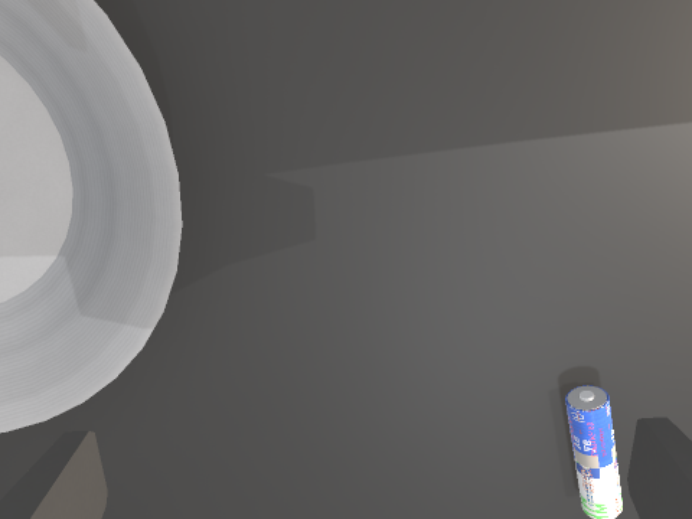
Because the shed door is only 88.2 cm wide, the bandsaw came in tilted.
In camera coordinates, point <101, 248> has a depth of 21.6 cm.
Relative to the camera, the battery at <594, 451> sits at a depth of 24.1 cm.
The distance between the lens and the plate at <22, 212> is 21.8 cm.
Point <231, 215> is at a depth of 22.2 cm.
